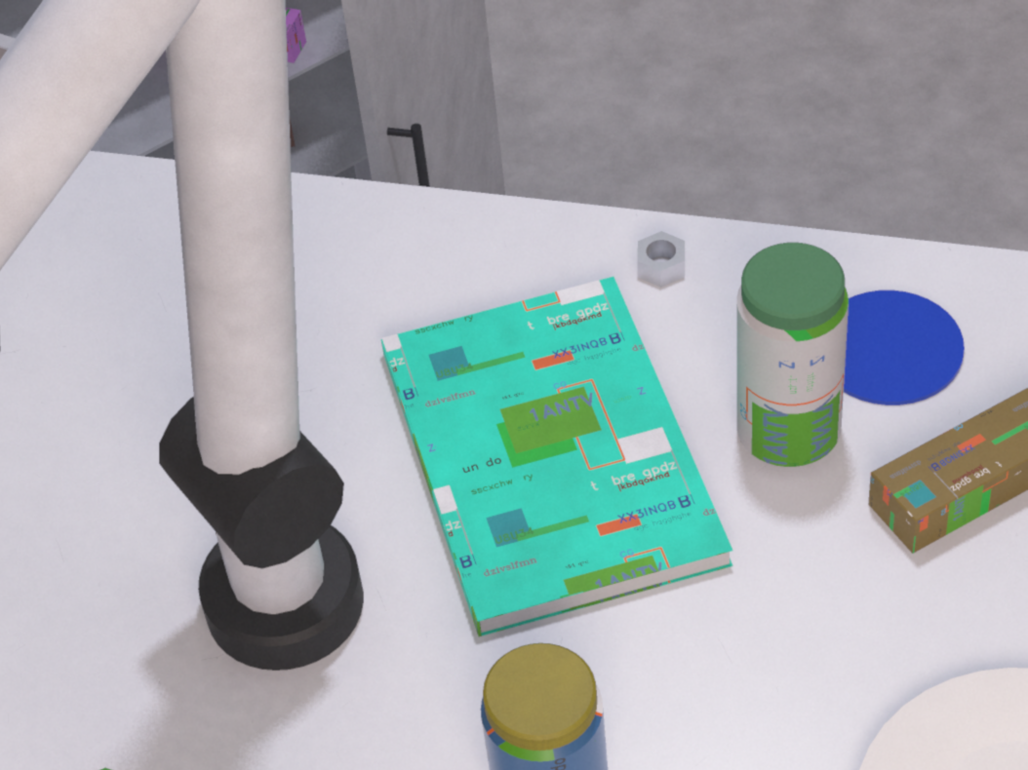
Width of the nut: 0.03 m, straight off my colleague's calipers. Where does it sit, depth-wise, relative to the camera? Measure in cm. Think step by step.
Real size = 3.0 cm (from the question)
Opposite edges: (637, 259), (685, 259)
Size in the image = 685 − 637 = 48 px
Focal length ≈ 2350 px
Depth = focal length × real size / size in the image = 2350 × 3.0 / 48 = 146.9 cm
